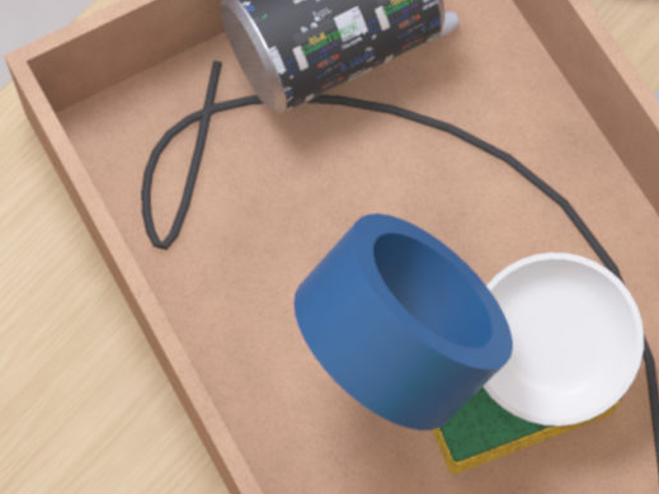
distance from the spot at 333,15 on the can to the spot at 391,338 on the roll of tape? 0.215 metres
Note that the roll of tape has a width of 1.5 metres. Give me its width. Roughly 0.098 metres. The 1.5 metres figure must have the wrong number or unit.
